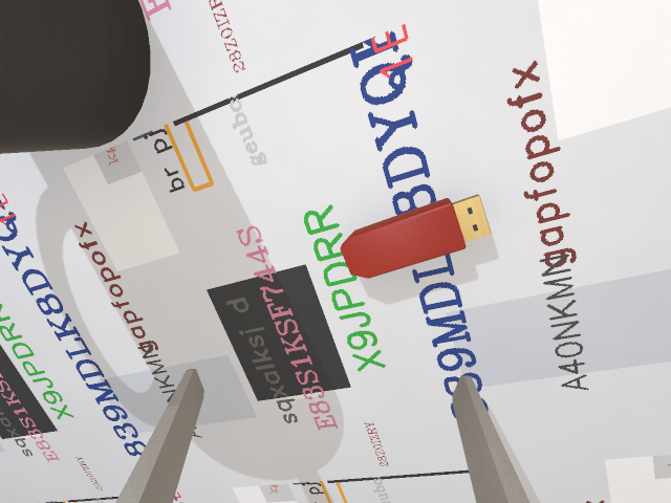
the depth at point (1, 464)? 22.7 cm
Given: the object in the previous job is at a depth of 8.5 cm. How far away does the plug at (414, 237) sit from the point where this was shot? 11.9 cm
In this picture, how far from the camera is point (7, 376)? 19.7 cm
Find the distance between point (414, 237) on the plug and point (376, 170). 2.7 cm
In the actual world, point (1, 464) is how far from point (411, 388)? 27.4 cm
